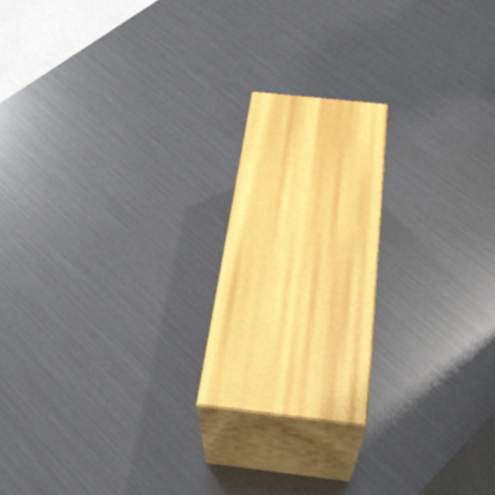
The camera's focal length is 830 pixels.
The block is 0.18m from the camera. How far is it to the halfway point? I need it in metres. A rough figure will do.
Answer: 0.09
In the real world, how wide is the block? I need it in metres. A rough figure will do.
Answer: 0.03
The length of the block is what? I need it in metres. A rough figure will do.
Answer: 0.09
